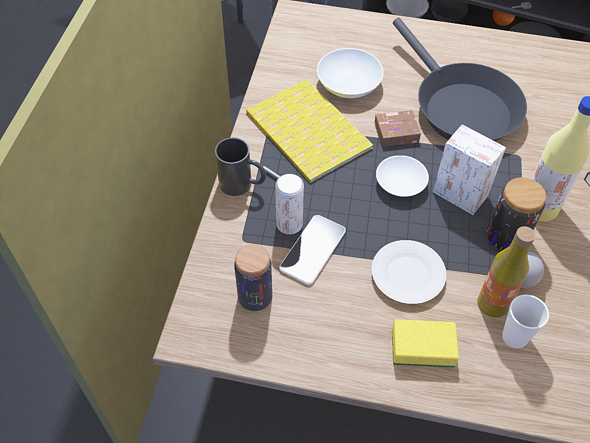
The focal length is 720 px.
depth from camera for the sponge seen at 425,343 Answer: It's about 1.27 m away.
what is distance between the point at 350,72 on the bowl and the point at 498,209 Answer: ~0.54 m
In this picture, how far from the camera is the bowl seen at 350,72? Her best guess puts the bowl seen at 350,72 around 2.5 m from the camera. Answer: Looks like 1.71 m.
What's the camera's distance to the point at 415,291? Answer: The depth is 1.37 m.
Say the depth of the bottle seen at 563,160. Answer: 1.32 m from the camera.
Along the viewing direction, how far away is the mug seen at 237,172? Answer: I'd estimate 1.44 m.
